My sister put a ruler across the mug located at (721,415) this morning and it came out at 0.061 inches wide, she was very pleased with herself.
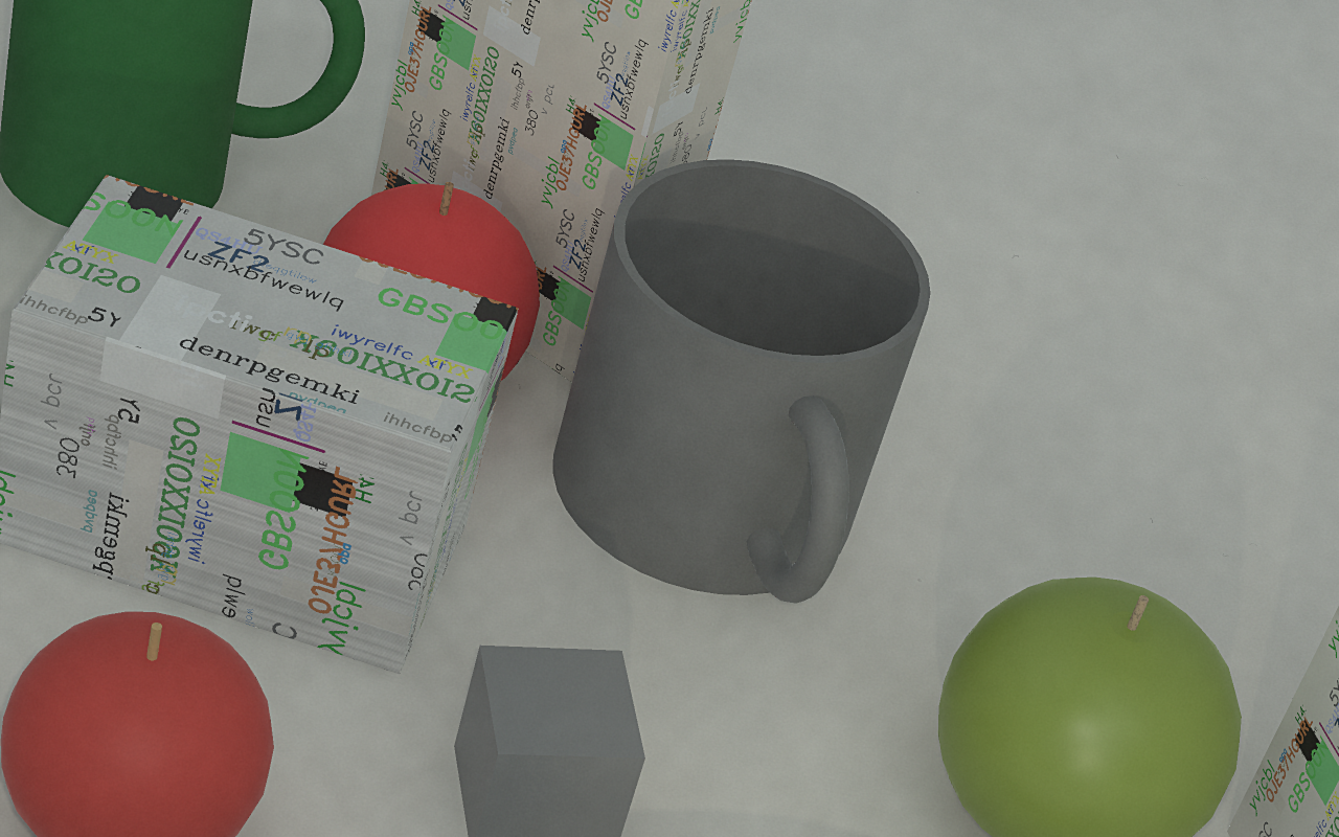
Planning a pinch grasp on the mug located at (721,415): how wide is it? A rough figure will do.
About 3 inches, going by the photo. Is 0.061 inches a typo?
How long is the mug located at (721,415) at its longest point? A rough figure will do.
Around 5 inches.
